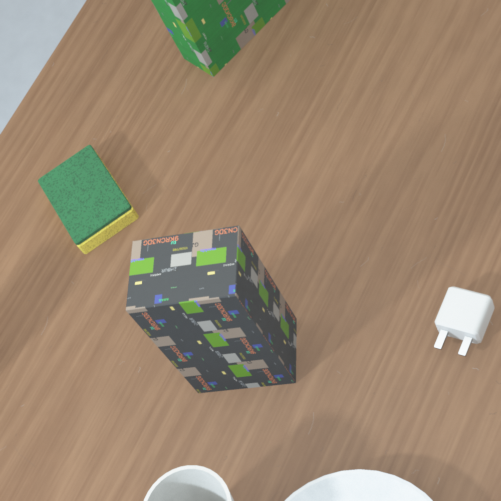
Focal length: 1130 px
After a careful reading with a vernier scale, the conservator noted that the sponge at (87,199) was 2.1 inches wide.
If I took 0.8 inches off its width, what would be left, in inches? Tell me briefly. That would be 1.3 inches.
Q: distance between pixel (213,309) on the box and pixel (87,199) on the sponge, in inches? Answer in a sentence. The 3D distance between pixel (213,309) on the box and pixel (87,199) on the sponge comes to 9.8 inches.
